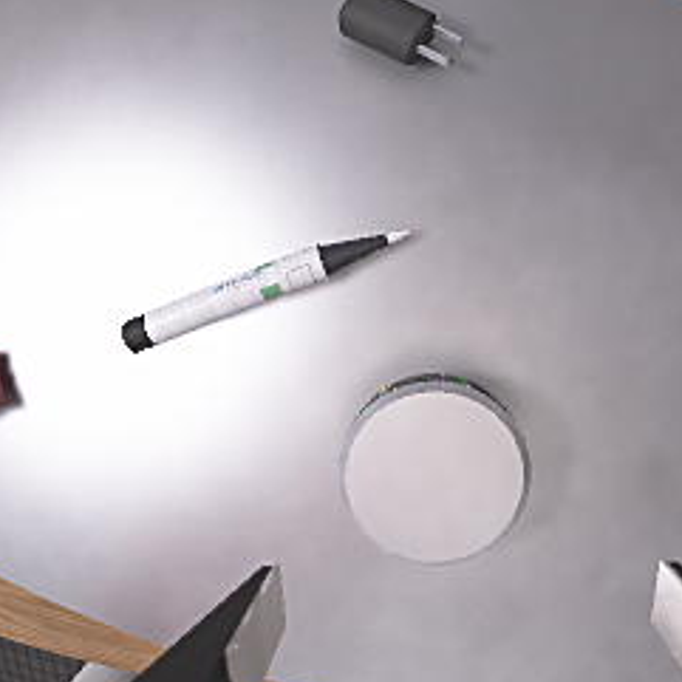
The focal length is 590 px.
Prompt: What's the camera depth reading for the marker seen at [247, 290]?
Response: 26.9 cm.

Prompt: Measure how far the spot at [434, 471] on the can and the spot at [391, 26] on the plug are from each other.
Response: 19.9 cm.

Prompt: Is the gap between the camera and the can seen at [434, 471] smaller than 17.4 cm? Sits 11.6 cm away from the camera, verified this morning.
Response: Yes.

